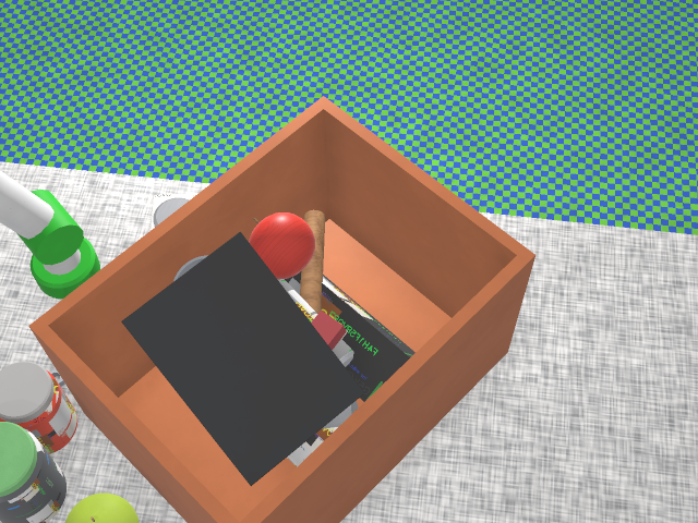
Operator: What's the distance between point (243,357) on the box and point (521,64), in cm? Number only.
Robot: 163.7
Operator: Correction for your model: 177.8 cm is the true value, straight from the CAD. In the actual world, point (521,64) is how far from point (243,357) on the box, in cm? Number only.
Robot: 177.8
